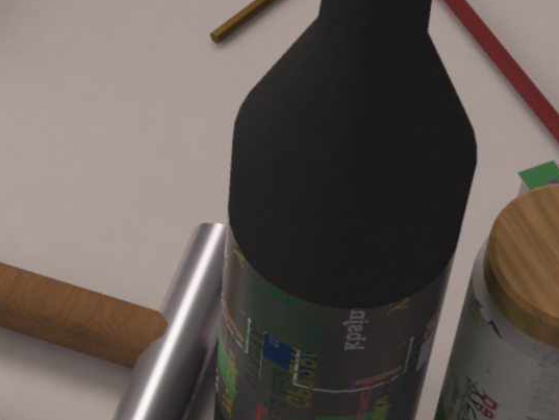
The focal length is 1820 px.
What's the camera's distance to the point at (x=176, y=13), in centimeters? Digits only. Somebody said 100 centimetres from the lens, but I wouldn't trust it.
84.5
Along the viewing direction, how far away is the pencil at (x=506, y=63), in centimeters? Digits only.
82.7
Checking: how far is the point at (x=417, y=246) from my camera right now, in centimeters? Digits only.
55.5
